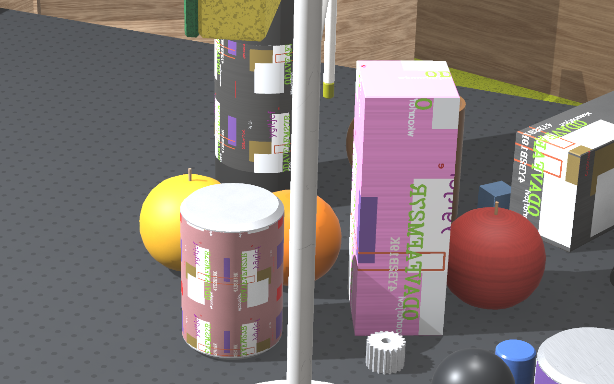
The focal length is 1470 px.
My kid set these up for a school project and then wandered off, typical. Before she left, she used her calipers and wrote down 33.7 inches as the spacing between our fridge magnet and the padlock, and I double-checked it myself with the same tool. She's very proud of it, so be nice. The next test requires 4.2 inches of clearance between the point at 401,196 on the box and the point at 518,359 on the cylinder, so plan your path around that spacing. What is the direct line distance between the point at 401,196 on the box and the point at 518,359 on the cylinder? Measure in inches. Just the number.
5.5
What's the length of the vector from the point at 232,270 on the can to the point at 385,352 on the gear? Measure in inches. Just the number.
4.9
